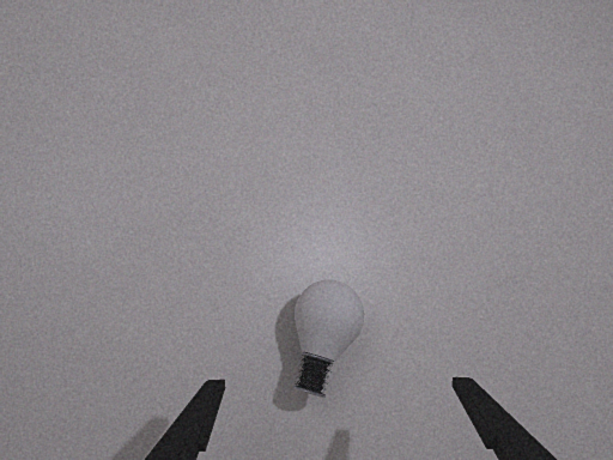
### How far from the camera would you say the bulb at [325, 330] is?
17.5 cm

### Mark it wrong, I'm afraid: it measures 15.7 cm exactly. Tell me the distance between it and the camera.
15.7 cm

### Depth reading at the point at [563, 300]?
22.6 cm

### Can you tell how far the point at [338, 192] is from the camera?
21 cm

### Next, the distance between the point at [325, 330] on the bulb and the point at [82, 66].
17.9 cm

